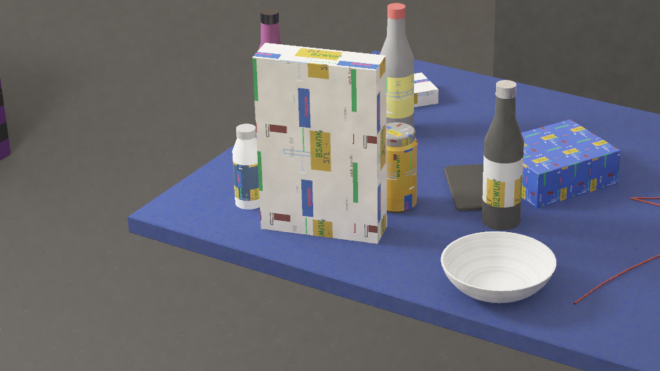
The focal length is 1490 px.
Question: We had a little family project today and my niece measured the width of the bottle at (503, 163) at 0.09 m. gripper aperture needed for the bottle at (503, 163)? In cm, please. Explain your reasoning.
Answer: True span ≈ 9.0 cm (from the question)
So the width is 9.0 cm.
